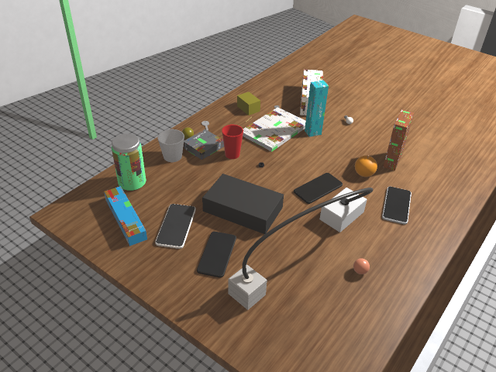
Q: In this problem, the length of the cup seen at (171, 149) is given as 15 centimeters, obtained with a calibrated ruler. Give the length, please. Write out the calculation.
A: True size ≈ 15.0 cm, as given
So the length is 15.0 cm.
